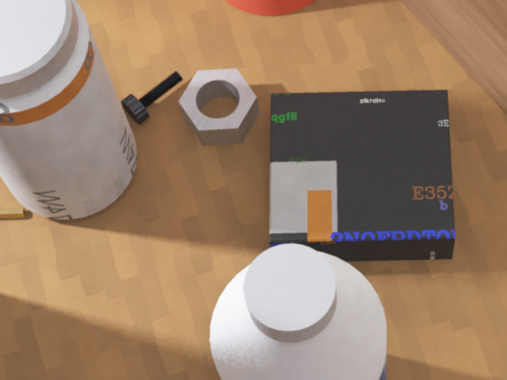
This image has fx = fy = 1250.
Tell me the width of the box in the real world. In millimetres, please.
approximately 82 millimeters
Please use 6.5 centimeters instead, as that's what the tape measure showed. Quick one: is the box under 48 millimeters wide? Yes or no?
no
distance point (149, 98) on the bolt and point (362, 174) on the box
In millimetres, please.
approximately 92 millimeters
